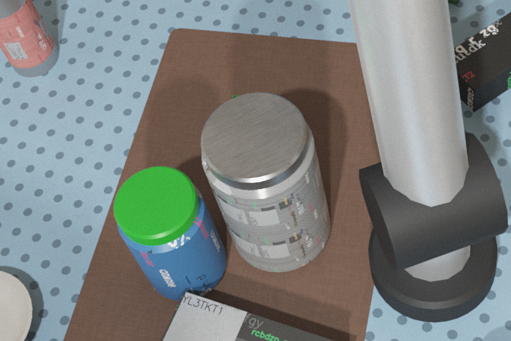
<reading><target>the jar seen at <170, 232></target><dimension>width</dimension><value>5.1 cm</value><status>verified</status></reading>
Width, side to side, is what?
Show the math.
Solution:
Real span = 5.1 cm, as given
Answer: 5.1 cm
